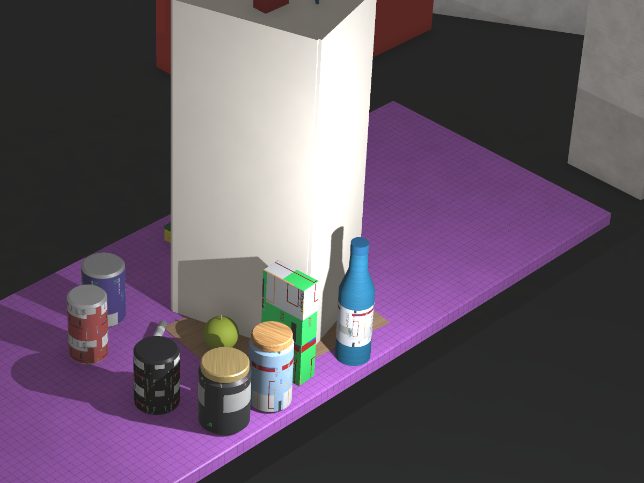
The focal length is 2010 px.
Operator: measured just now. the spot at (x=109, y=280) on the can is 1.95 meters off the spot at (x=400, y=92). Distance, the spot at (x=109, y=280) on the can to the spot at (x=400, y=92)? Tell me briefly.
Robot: 1.95 meters
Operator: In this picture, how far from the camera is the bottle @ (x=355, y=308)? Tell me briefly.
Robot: The depth is 2.9 meters.
